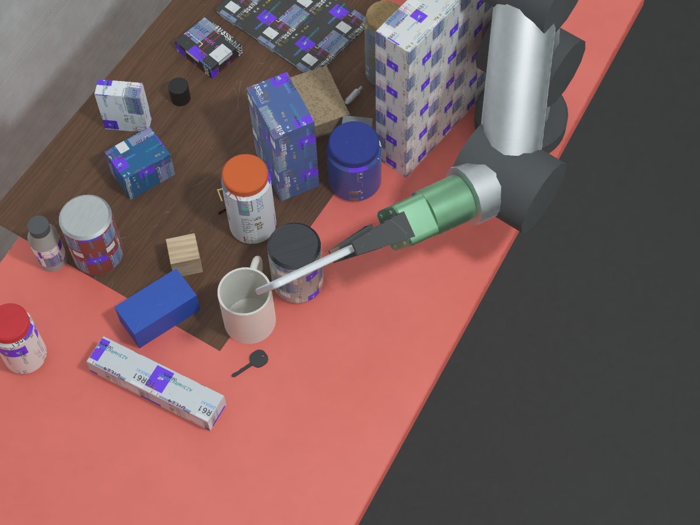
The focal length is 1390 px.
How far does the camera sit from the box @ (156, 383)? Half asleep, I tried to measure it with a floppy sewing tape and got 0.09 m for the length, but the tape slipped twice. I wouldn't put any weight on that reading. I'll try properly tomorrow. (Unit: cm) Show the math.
Actual size ≈ 20.0 cm
Opposite edges: (92, 351), (219, 414)
Size in pixels = sqrt((219 - 92)^2 + (414 - 351)^2) = 142 px
Distance = focal length * actual size / size in pixels = 1390 * 20.0 / 142 = 195.8 cm
